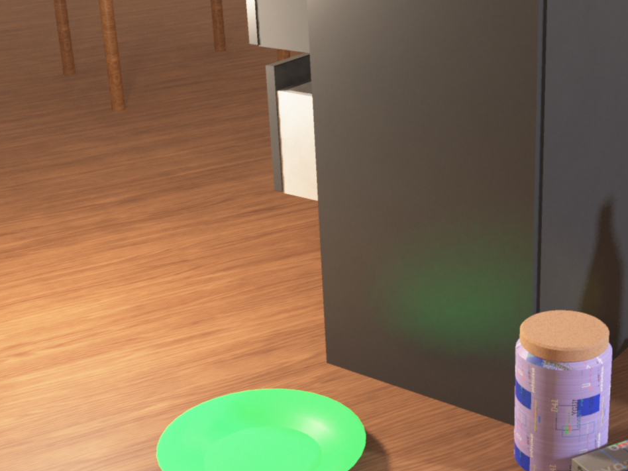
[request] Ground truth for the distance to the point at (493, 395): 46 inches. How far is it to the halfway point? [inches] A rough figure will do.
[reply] 23 inches
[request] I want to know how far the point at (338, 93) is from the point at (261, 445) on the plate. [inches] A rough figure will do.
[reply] 14 inches
